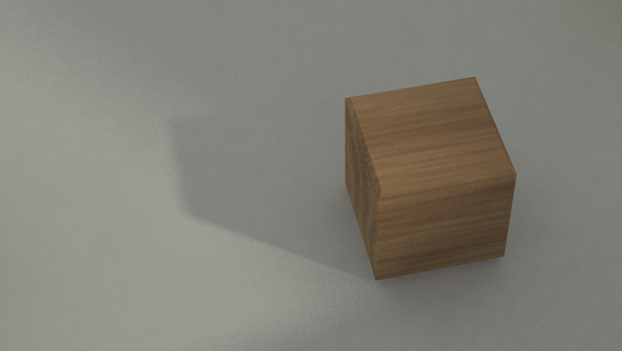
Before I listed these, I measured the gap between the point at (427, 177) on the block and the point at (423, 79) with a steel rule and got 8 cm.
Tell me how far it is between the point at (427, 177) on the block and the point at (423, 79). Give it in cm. 8 cm
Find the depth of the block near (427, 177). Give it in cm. 32.3 cm
